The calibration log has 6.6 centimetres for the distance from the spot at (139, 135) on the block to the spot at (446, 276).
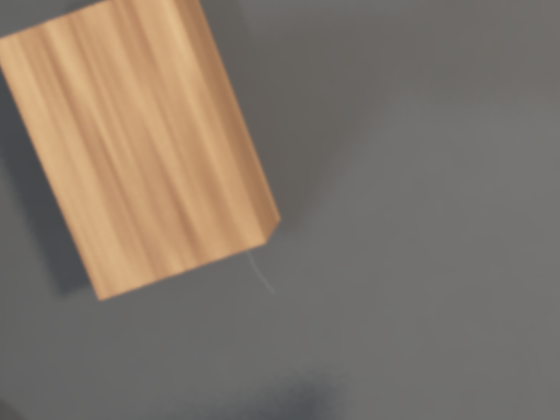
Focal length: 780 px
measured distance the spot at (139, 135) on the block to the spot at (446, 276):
6.6 centimetres
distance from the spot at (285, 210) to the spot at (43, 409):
6.6 centimetres
